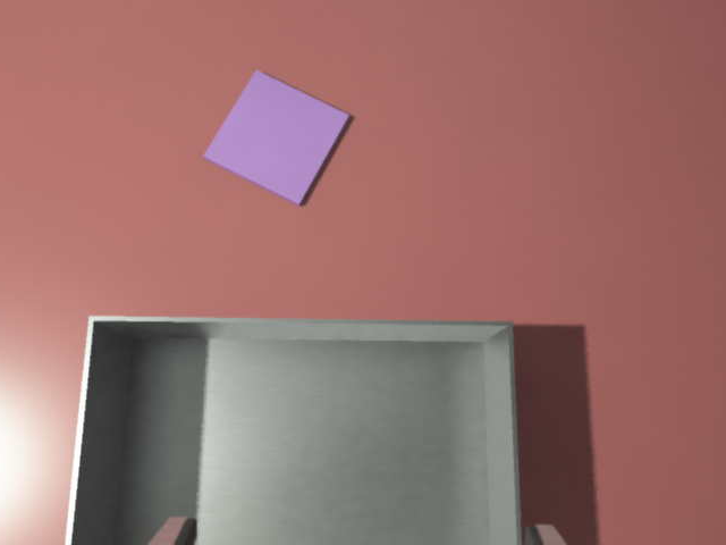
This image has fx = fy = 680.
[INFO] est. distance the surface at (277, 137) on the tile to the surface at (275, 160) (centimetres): 1.7
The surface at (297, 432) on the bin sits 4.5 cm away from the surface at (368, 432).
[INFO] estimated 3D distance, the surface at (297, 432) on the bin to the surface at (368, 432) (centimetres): 4.5
